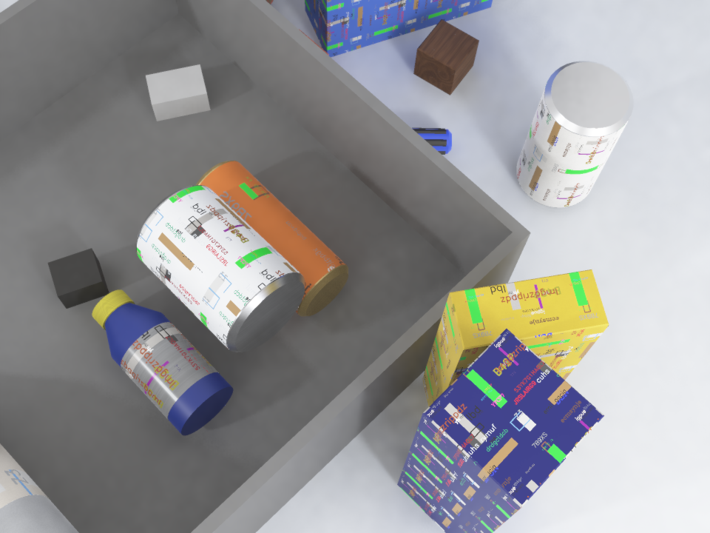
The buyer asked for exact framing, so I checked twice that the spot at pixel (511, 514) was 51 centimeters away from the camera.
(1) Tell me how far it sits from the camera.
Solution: 51 centimeters
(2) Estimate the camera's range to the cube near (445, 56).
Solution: 80.2 centimeters
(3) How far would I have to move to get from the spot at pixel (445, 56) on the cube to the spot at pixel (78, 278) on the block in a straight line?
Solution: 35.6 centimeters
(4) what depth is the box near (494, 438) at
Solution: 49.8 centimeters
